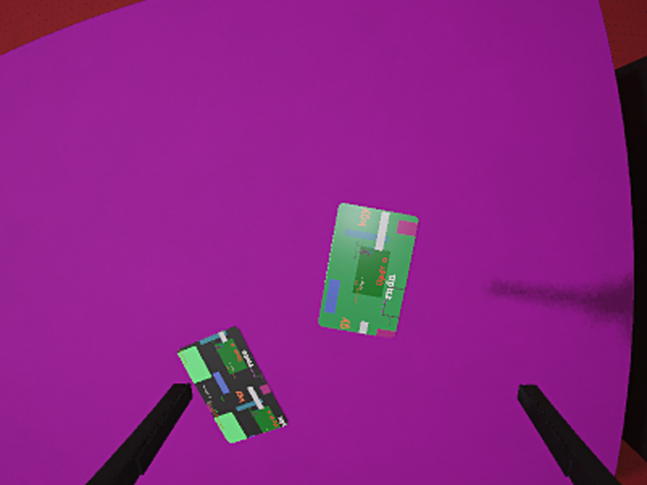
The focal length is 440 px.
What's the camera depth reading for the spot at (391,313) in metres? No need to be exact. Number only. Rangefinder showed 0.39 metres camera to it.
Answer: 0.39
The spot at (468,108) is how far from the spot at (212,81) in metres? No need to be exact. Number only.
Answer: 0.24
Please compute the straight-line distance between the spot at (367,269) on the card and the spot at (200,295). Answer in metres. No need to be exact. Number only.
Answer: 0.16
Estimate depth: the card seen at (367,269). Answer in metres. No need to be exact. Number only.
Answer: 0.39
